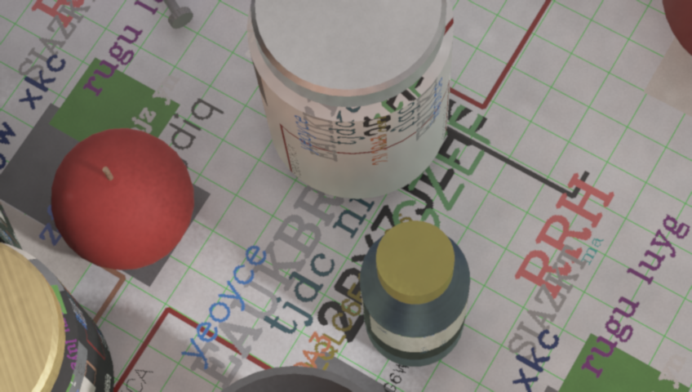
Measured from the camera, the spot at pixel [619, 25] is 69 centimeters away.
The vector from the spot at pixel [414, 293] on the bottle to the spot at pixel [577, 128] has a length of 16 centimeters.
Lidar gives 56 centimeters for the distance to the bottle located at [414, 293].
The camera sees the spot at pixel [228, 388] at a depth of 55 centimeters.
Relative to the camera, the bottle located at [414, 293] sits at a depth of 56 centimeters.
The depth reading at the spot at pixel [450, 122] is 68 centimeters.
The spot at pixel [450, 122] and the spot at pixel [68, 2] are 19 centimeters apart.
